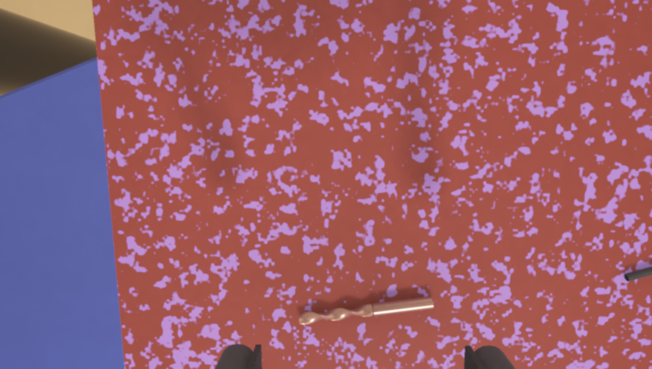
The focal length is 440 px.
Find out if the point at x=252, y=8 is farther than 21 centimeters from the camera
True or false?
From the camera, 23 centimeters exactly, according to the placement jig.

true

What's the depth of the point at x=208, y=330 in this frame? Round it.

25 centimeters

